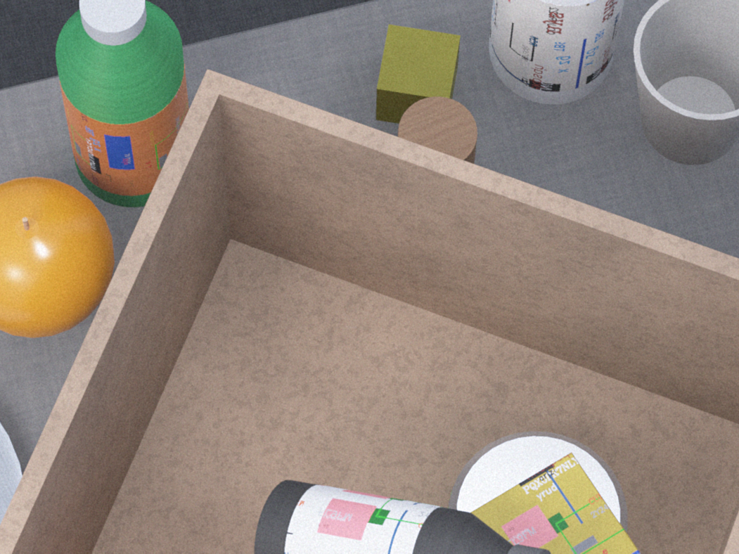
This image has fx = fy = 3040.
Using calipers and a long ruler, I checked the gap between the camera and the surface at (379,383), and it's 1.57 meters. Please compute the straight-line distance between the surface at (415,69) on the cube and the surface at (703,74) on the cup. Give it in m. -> 0.16 meters
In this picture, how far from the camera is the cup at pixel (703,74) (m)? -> 1.63 meters
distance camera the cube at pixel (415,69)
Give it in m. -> 1.6 meters
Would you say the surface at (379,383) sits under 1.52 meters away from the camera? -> No
